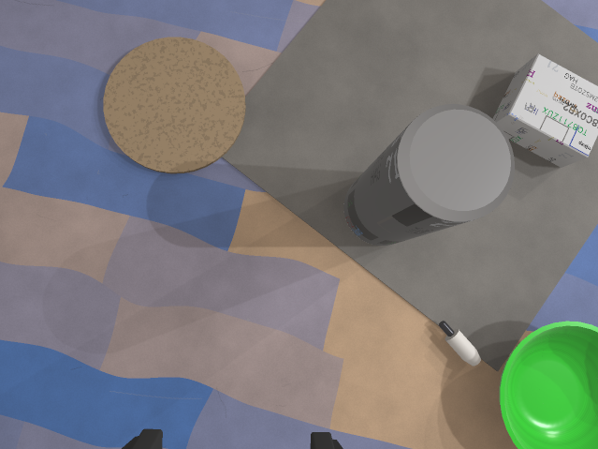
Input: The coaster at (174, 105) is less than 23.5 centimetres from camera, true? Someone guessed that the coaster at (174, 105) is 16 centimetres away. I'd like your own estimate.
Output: No.
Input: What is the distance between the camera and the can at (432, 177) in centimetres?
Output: 20.1 centimetres.
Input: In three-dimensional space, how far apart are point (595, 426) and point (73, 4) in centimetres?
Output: 47.1 centimetres.
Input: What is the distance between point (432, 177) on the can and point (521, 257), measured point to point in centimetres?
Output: 17.9 centimetres.
